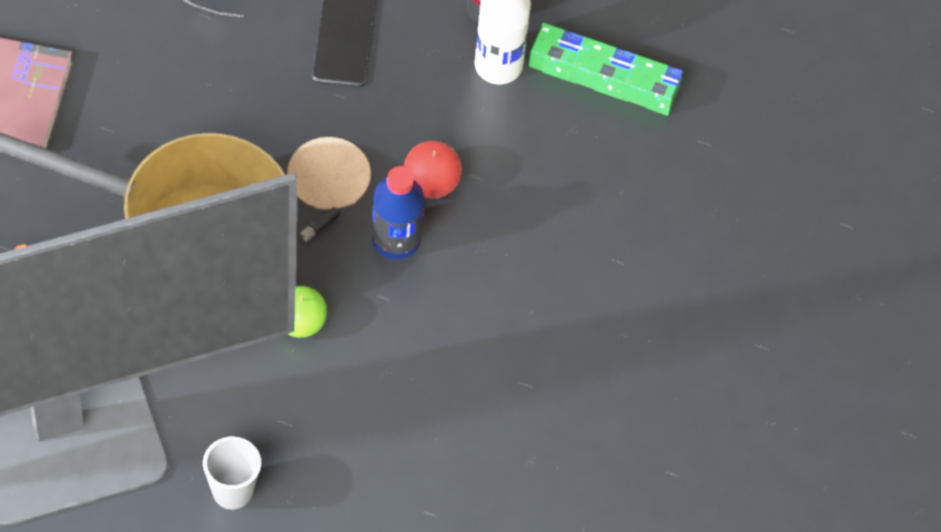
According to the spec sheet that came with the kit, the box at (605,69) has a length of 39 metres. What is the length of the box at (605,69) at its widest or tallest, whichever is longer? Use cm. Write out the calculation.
39 metres can't be right, so I'll go by the picture.
Distance from the camera ≈ 400.5 cm
Edge pixels: (535, 44), (676, 93)
Span in pixels = sqrt((676 - 535)^2 + (93 - 44)^2) = 149 px
Focal length ≈ 3180 px
Actual span = distance from the camera * span in pixels / focal length = 400.5 * 149 / 3180 = 18.8 cm
